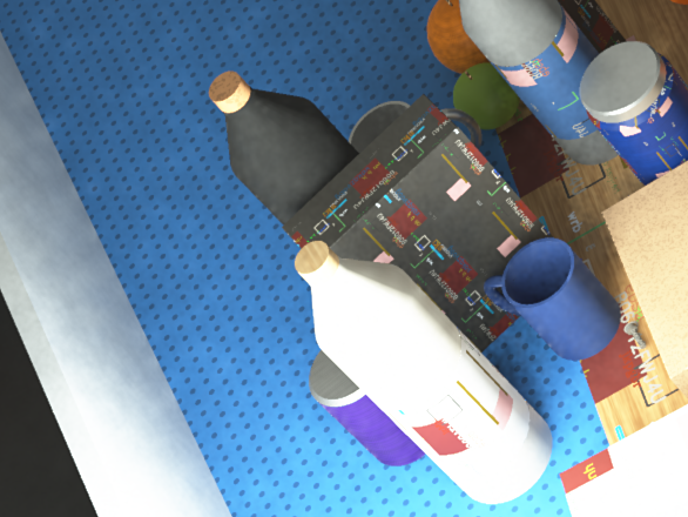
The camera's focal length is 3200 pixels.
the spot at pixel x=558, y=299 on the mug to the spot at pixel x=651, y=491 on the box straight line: 0.2 metres
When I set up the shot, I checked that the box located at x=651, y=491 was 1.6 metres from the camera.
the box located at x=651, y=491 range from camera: 1.6 metres
